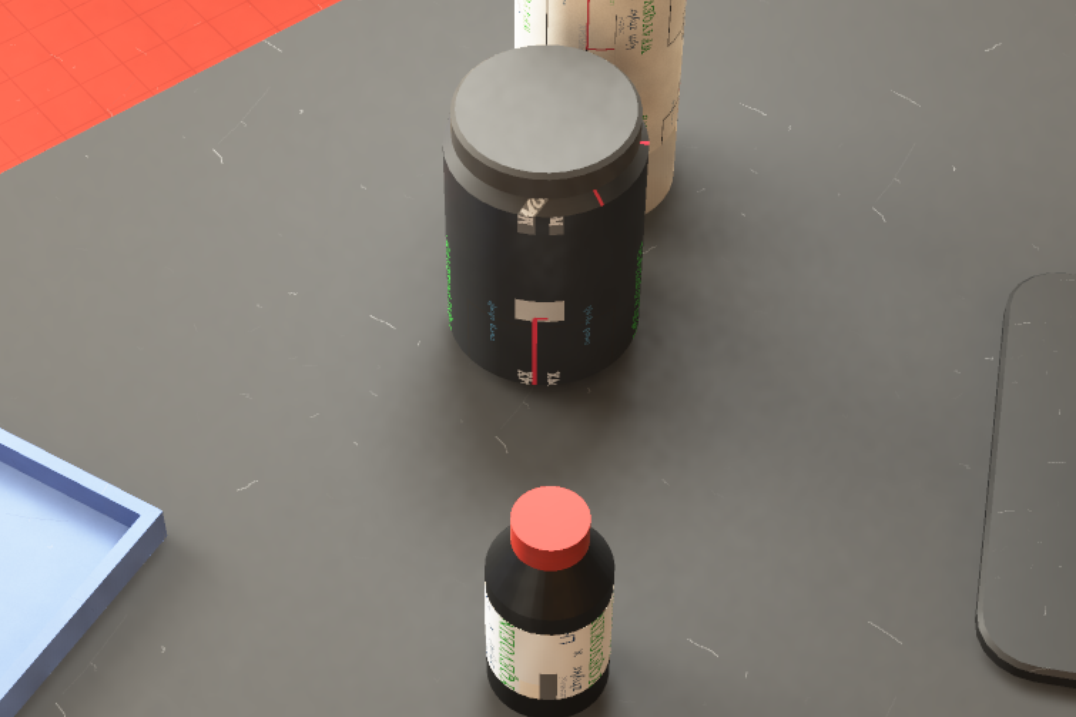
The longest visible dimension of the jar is 15cm.
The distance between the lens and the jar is 99cm.
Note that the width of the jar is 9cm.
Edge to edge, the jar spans 9cm.
